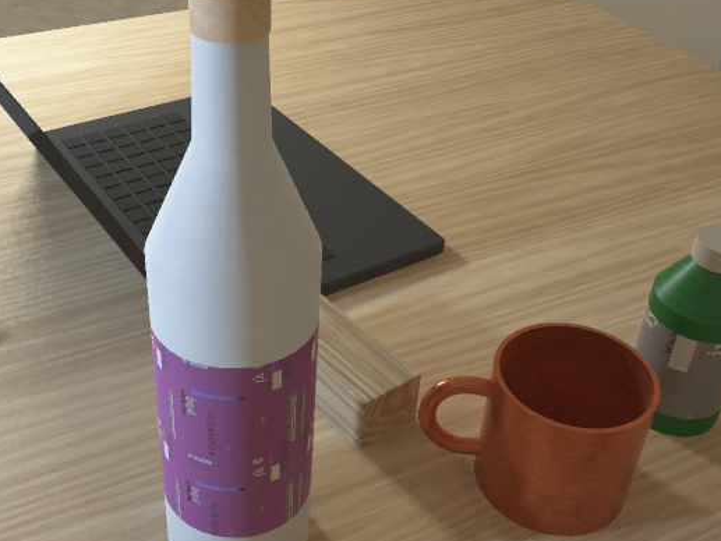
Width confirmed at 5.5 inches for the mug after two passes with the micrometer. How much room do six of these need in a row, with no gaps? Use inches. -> 33 inches
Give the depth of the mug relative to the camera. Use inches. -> 23.8 inches
